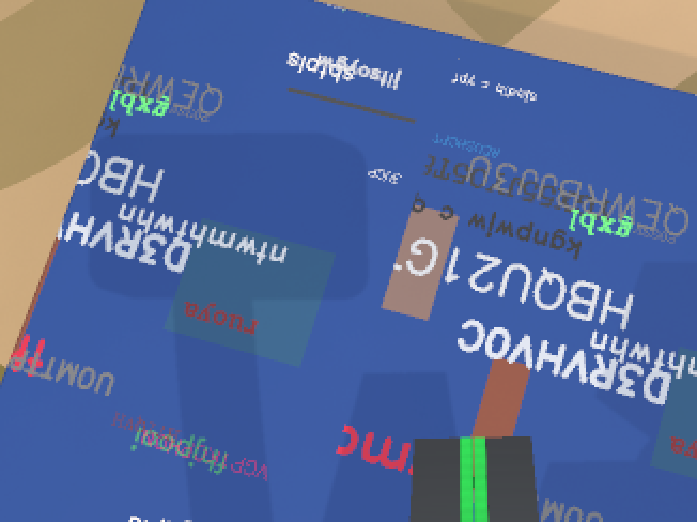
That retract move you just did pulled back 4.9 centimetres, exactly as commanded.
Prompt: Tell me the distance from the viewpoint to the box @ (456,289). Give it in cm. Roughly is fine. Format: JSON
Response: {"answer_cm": 23}

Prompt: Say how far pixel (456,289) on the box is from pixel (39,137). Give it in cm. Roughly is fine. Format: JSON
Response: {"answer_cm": 13}

